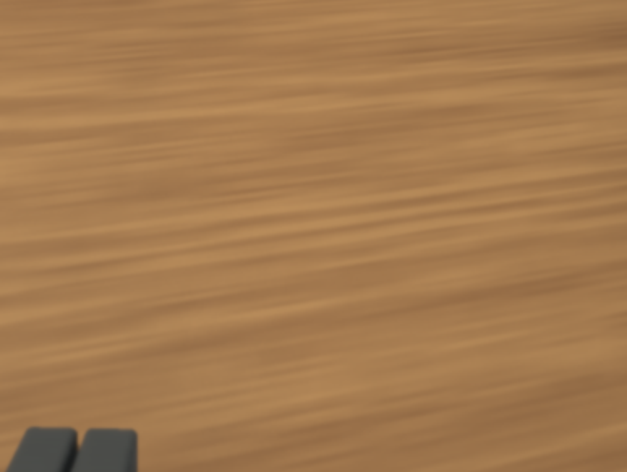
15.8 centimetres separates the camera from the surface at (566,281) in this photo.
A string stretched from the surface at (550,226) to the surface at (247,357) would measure 7.2 centimetres.
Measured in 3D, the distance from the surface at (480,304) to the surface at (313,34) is 7.4 centimetres.
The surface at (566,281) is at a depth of 15.8 centimetres.
